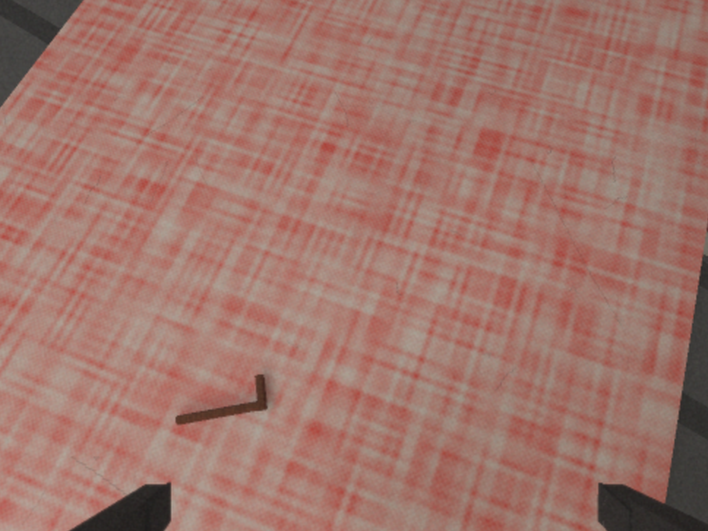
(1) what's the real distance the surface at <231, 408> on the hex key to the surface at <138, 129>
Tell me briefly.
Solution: Close to 5.4 inches.
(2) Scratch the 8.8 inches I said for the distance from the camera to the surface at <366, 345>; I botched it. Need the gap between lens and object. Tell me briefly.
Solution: Around 8.2 inches.
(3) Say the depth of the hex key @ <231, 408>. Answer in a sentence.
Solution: The hex key @ <231, 408> sits about 7.8 inches away.
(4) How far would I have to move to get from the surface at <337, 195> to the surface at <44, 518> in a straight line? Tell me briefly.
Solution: 6.3 inches or so.
